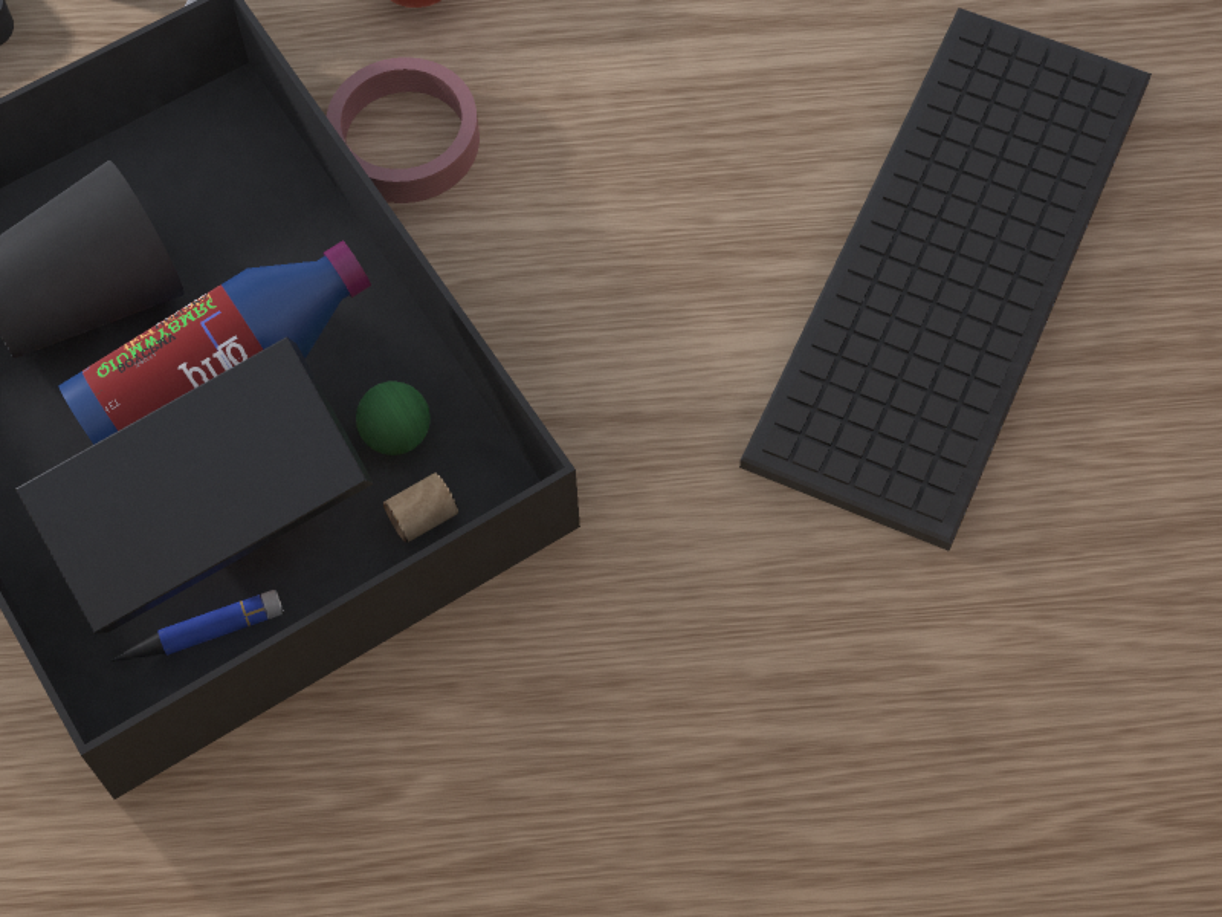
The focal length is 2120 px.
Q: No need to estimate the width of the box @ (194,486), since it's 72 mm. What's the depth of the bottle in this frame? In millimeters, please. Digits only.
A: 936
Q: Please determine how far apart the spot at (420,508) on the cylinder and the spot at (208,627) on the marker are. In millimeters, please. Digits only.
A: 109
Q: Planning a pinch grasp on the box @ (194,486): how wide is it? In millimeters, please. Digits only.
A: 72
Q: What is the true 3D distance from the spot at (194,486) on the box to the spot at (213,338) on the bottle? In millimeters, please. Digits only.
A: 72
